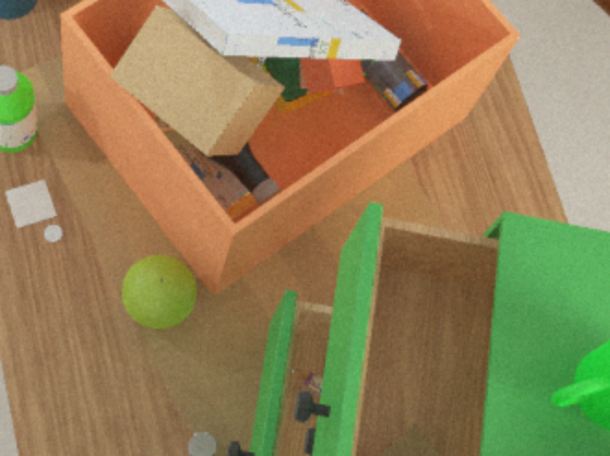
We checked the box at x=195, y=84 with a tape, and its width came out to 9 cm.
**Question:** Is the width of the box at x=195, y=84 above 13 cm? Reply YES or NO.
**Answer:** NO.

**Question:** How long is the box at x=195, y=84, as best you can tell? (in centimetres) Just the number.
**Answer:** 16

